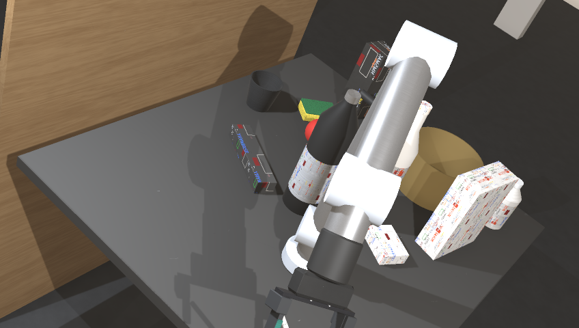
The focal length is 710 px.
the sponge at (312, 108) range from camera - 1857 millimeters
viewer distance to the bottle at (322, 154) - 1462 millimeters
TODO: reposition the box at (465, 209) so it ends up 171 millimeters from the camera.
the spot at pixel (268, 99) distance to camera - 1785 millimeters
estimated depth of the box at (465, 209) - 1516 millimeters
